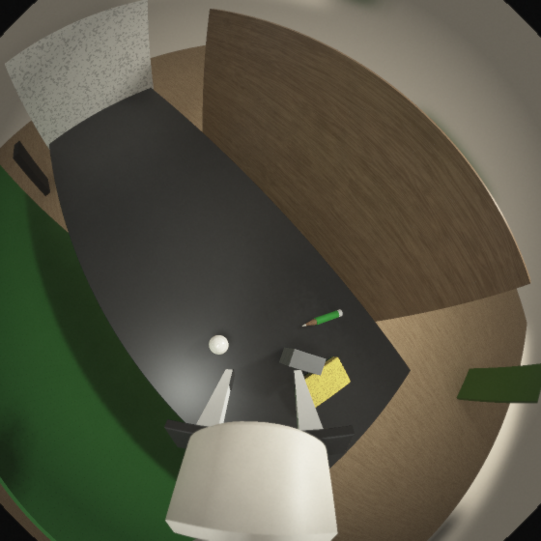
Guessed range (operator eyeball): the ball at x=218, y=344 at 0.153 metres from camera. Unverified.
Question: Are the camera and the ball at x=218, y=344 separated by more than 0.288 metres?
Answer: Yes.

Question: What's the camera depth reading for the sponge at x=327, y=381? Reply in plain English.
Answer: The sponge at x=327, y=381 has a depth from the camera of 0.435 metres.

